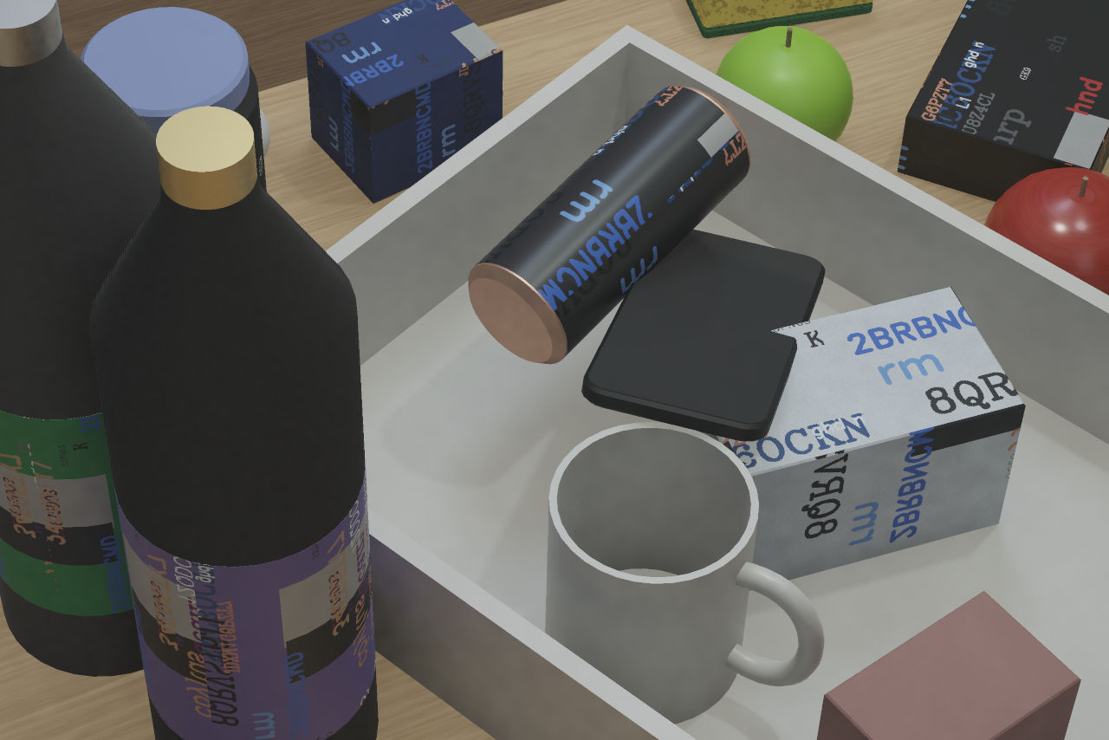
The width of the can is 5.2 centimeters.
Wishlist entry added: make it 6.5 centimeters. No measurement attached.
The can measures 5.2 centimeters across.
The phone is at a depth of 105.8 centimeters.
